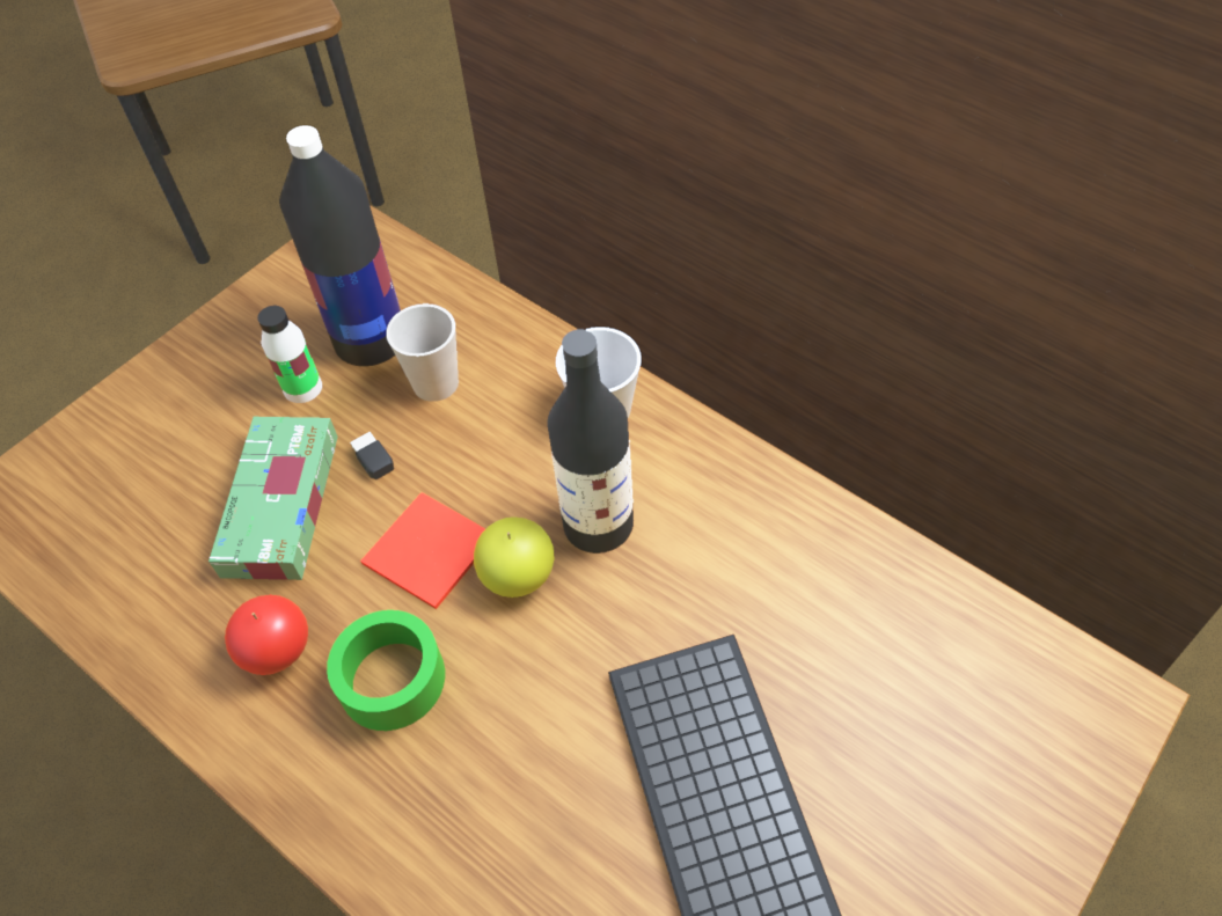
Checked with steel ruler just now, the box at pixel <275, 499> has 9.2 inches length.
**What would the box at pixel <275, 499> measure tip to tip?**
9.2 inches, going by the figure you gave.

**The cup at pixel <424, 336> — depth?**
That's 65 inches.

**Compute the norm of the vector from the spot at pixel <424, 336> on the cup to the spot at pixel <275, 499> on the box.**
It comes to 12.4 inches.

